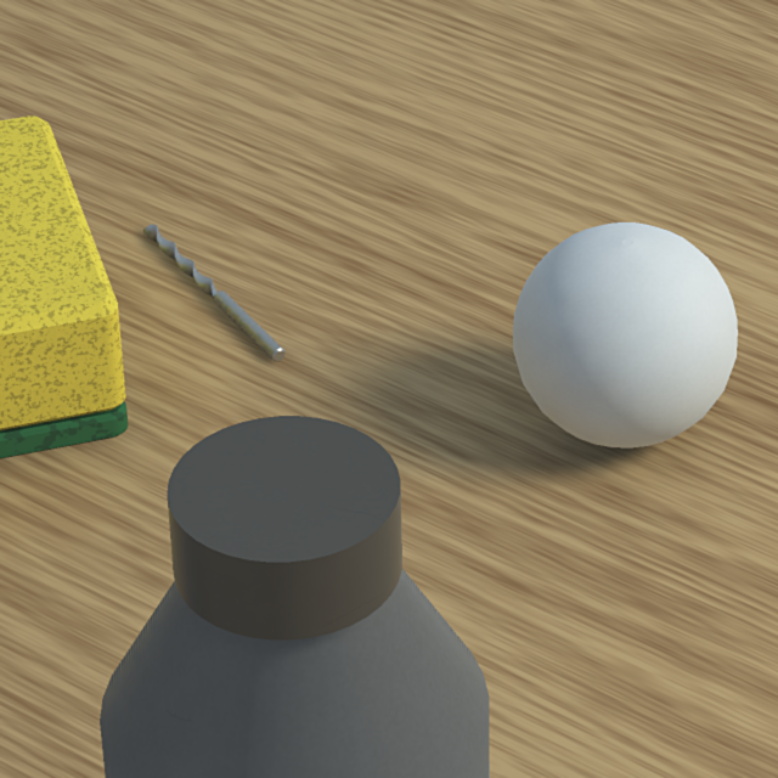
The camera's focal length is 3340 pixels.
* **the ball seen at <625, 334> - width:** 0.042 m
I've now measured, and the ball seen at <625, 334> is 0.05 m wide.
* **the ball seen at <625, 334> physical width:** 0.05 m
